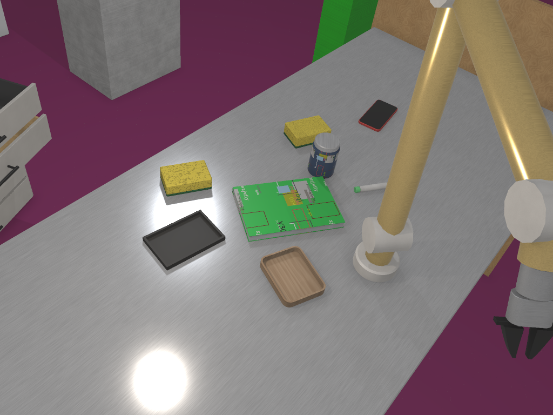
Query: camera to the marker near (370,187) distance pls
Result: 1367 millimetres
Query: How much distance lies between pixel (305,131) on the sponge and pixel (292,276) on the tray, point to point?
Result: 470 millimetres
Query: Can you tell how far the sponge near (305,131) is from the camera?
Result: 1458 millimetres
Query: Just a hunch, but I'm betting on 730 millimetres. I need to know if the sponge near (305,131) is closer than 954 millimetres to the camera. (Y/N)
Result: N
